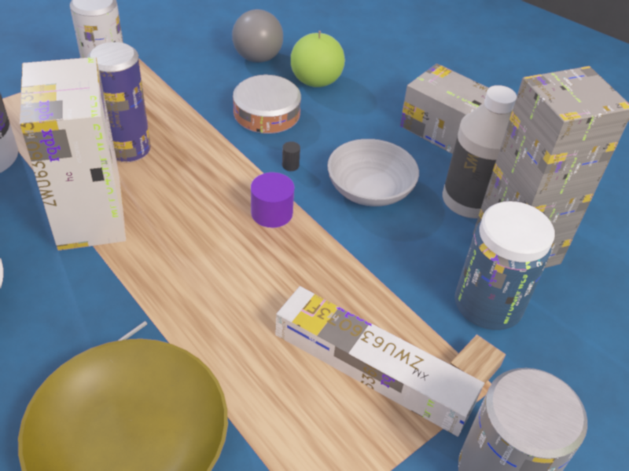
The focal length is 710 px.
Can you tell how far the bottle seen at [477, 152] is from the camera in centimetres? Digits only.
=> 74.9
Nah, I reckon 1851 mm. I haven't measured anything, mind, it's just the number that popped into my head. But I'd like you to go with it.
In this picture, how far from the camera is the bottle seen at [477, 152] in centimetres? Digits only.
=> 74.9
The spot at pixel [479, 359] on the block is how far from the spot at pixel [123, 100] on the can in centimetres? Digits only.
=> 45.9
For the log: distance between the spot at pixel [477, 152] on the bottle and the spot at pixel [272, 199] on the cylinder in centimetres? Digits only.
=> 22.1
